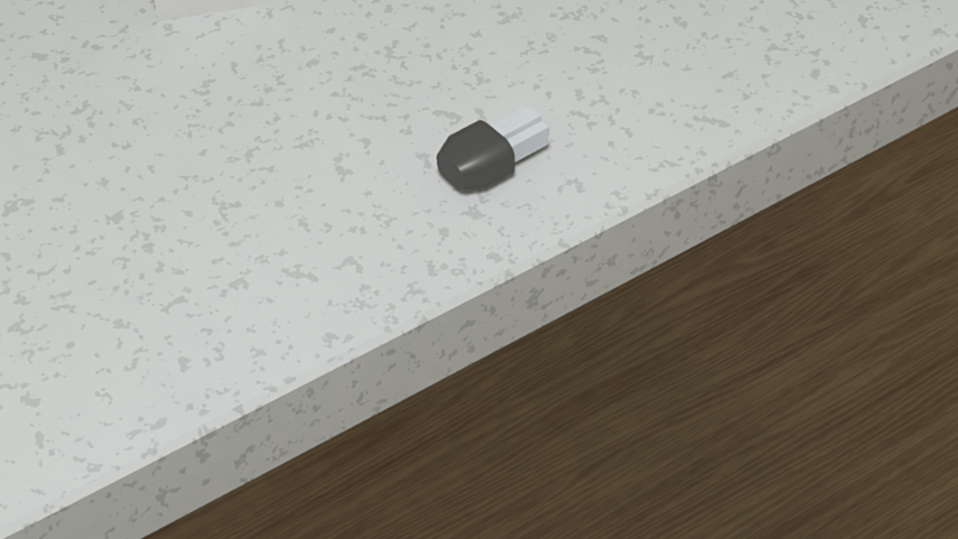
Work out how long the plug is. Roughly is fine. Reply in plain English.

The longest visible dimension of the plug is 3 centimetres.

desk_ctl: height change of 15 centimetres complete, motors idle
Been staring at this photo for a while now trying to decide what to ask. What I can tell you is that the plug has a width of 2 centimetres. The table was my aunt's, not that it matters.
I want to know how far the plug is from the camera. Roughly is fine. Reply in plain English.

Seen from the camera, the plug lies at a depth of 64 centimetres.

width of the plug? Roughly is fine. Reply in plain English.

The width of the plug is 2 centimetres.

